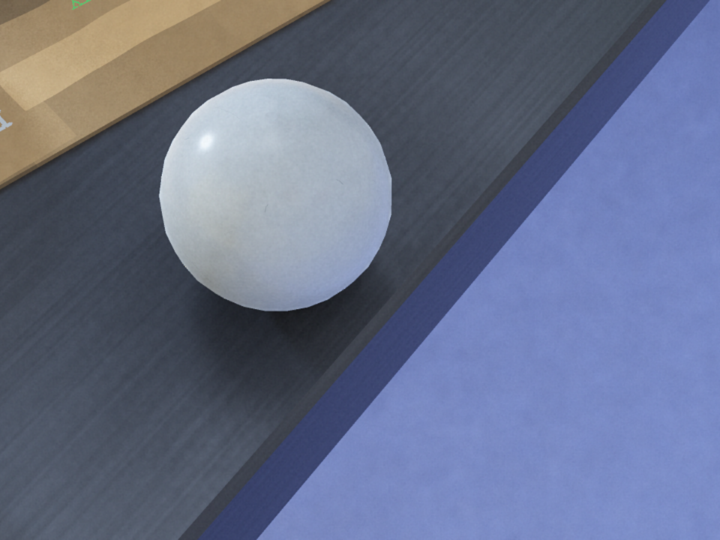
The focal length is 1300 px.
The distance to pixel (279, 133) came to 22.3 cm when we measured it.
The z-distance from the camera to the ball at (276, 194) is 22.1 cm.
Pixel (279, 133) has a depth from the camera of 22.3 cm.
